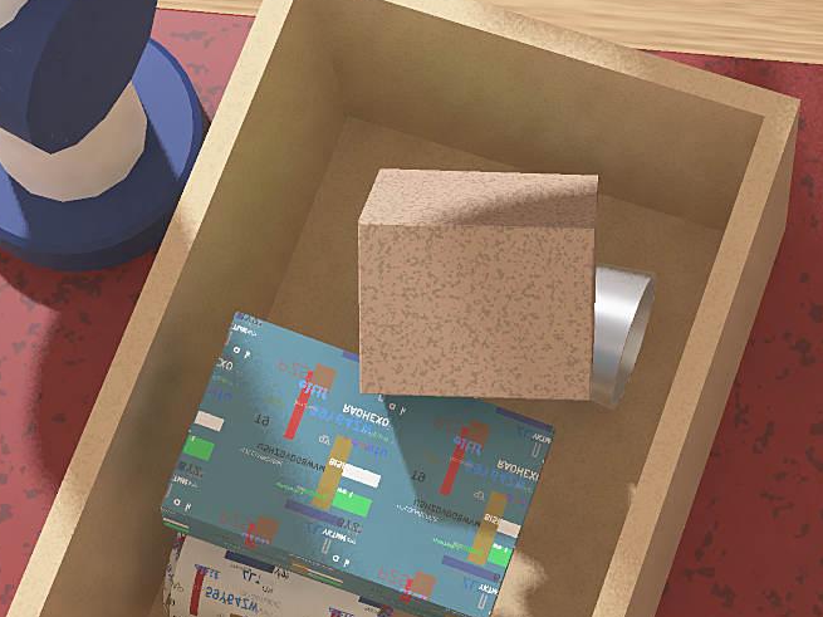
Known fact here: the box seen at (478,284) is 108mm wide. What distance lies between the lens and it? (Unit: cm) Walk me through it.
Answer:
Actual size = 10.8 cm, as given
Opposite edges: (359, 281), (594, 287)
Apparent size = sqrt((594 - 359)**2 + (287 - 281)**2) = 235 px
Focal length ~ 2430 px
Depth = focal length * actual size / apparent size = 2430 * 10.8 / 235 = 111.7 cm
